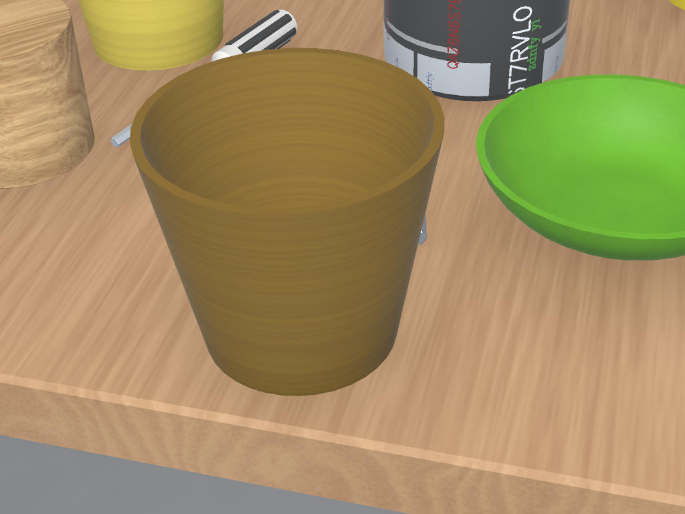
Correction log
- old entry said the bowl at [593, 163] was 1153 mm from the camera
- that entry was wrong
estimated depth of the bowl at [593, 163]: 443 mm
